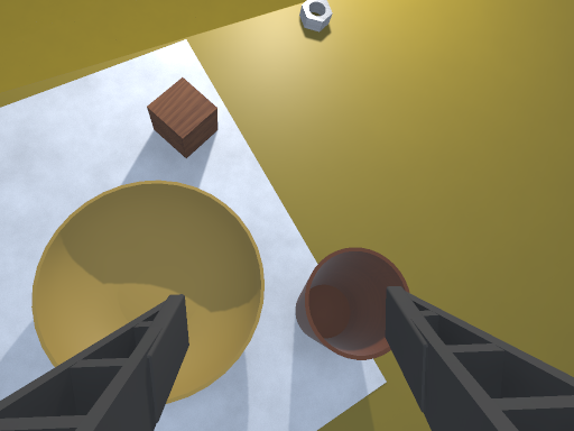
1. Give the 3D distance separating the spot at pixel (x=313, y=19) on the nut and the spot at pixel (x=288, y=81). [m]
0.08 m
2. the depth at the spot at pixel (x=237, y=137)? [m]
0.454 m
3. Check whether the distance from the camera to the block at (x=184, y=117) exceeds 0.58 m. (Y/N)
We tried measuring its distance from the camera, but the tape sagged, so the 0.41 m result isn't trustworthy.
N
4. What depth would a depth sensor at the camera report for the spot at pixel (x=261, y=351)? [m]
0.398 m
